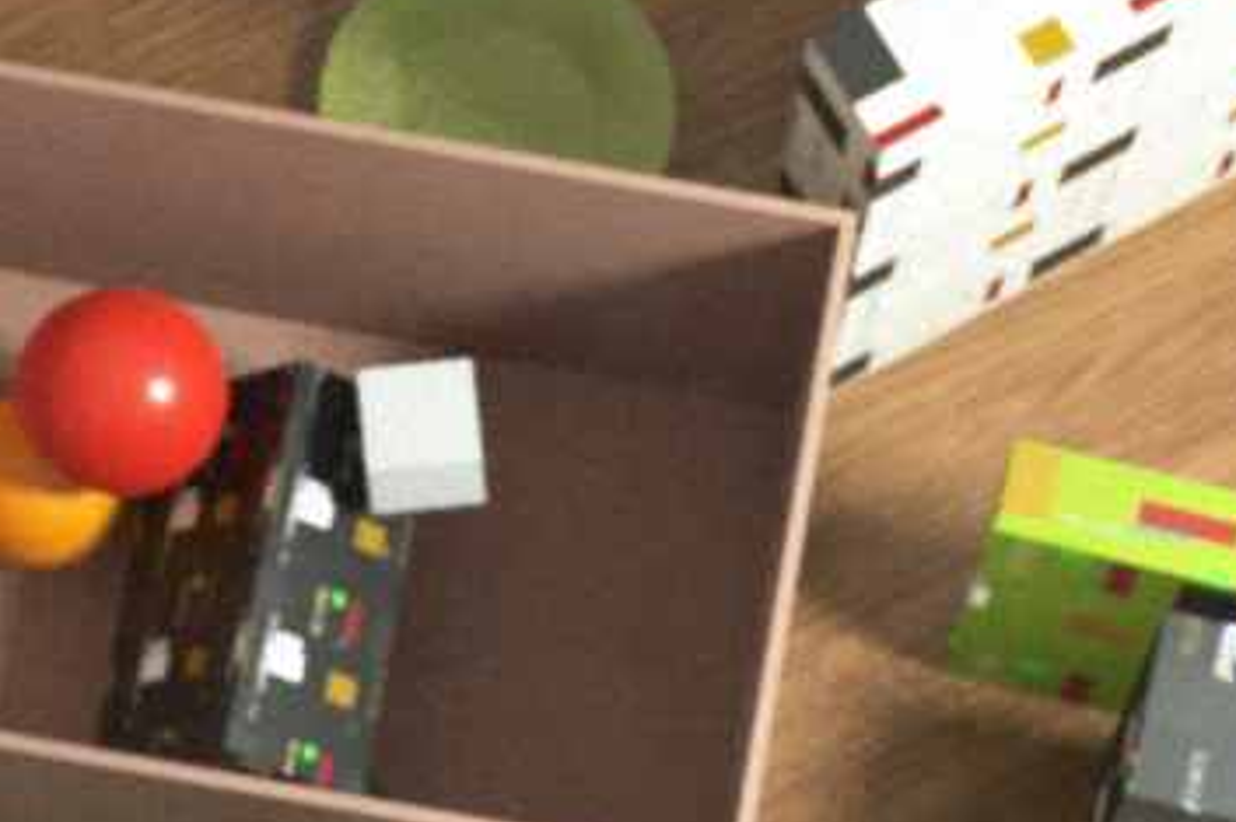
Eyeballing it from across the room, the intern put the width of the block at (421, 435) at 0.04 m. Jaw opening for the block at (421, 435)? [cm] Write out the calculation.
Depth: about 283.6 cm
Edges: (365, 442), (476, 431)
Span in the image = sqrt((476 - 365)^2 + (442 - 431)^2) = 112 px
Focal length: about 7510 px
True span = depth * span in the image / focal length = 283.6 * 112 / 7510 = 4.2 cm
